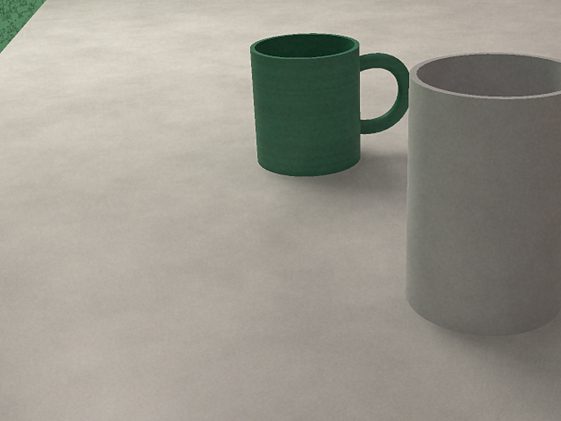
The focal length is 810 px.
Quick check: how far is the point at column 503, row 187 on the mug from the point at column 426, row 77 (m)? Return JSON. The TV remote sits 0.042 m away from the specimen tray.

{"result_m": 0.068}

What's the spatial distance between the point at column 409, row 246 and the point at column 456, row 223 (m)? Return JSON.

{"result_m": 0.037}

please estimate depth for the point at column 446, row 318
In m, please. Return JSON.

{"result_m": 0.354}

